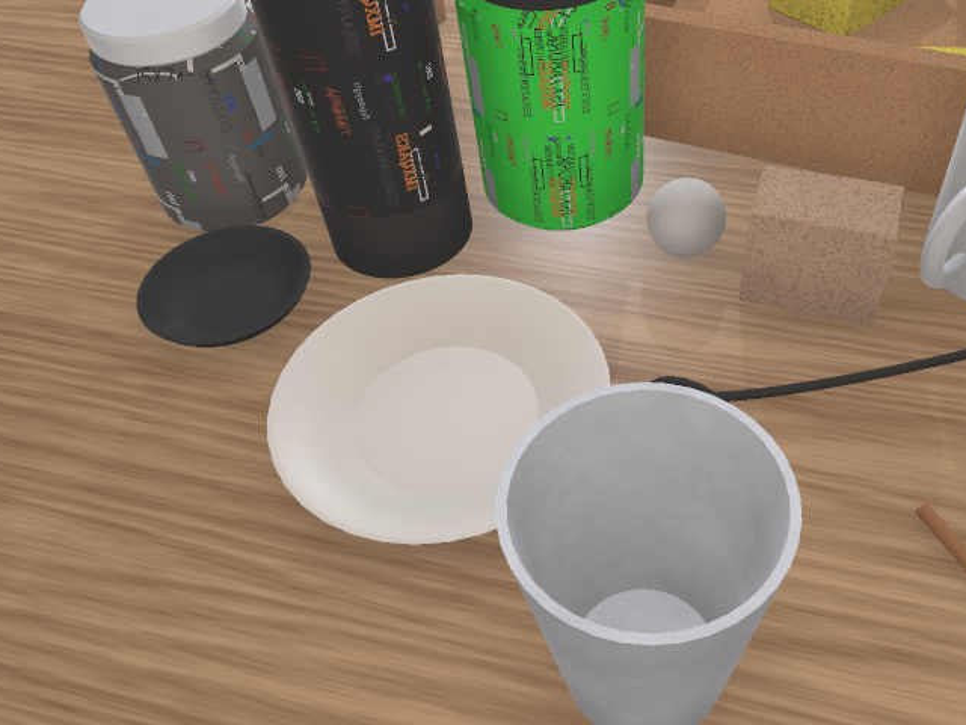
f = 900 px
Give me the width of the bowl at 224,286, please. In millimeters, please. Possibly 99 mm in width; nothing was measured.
84 mm.
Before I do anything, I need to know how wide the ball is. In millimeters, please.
38 mm.
